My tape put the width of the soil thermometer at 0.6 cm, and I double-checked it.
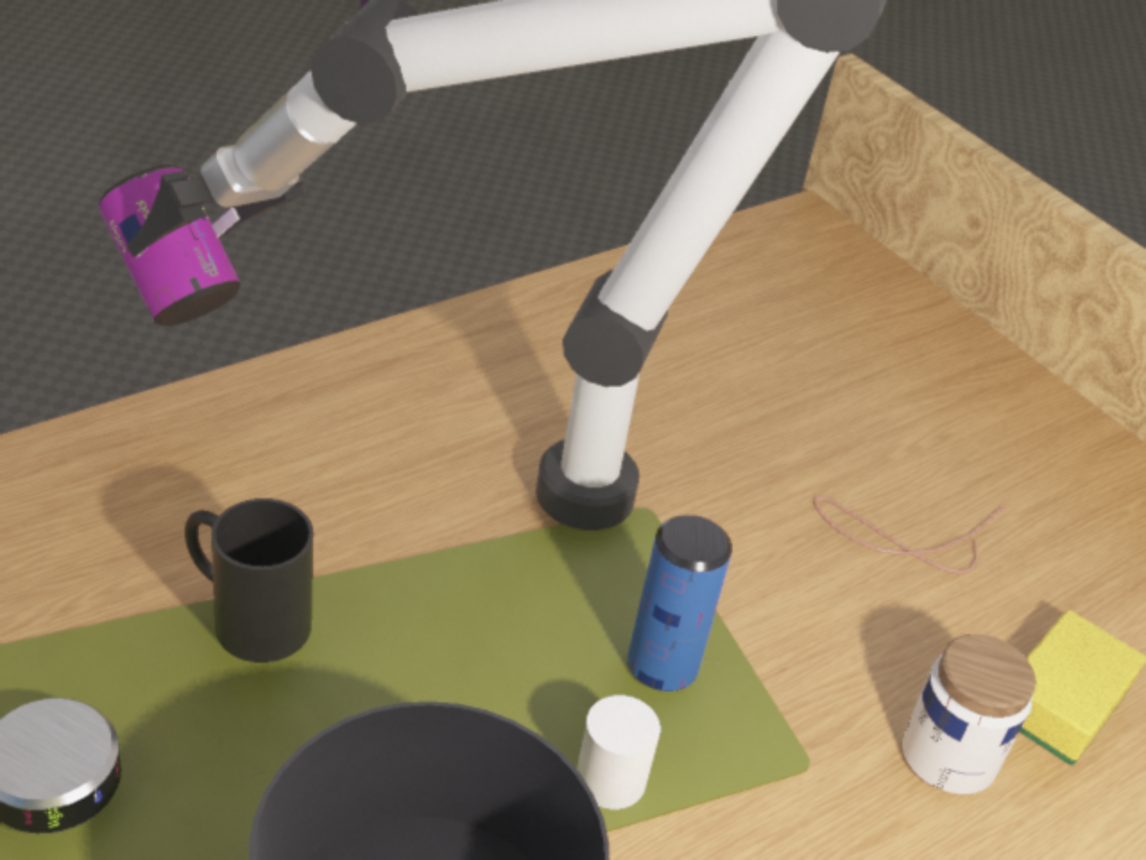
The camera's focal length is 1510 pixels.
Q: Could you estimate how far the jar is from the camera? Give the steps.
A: Real size ≈ 6.8 cm
Opposite edges: (922, 690), (1017, 737)
Apparent size = √((1017 − 922)² + (737 − 690)²) = 106 px
Distance = focal length × real size ÷ apparent size = 1510 × 6.8 ÷ 106 = 96.9 cm
